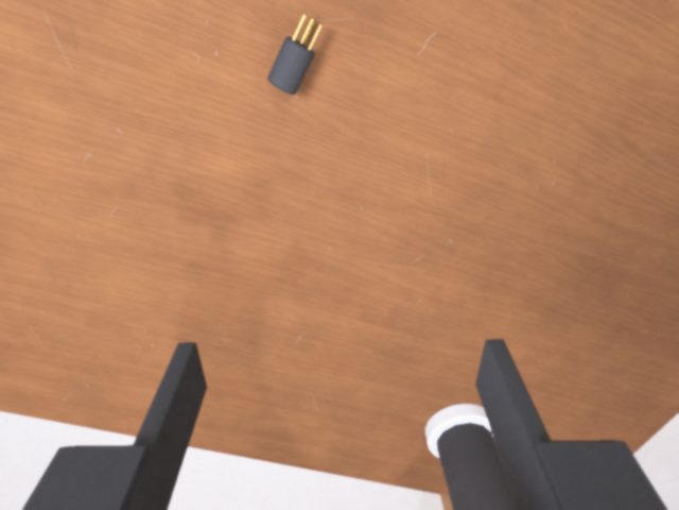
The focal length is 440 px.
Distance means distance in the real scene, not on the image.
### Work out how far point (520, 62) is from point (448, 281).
210 mm

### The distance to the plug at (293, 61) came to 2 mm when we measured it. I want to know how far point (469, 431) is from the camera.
521 mm

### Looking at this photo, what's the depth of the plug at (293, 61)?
That 2 mm doesn't fit this picture. I'd estimate 314 mm.

